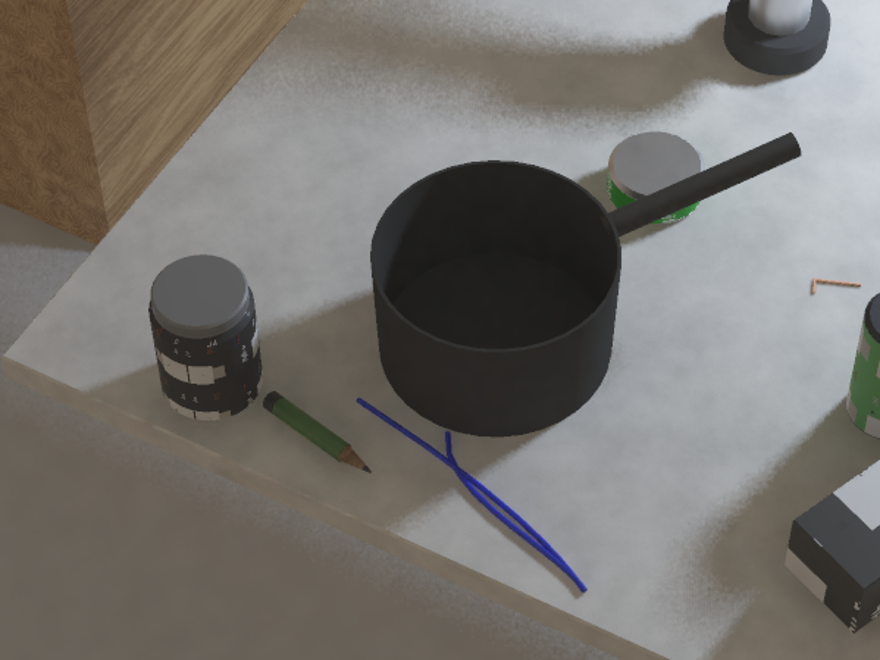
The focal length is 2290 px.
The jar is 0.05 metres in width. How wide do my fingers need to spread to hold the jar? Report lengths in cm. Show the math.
Real size ≈ 5.0 cm (your figure)
So the width is 5.0 cm.
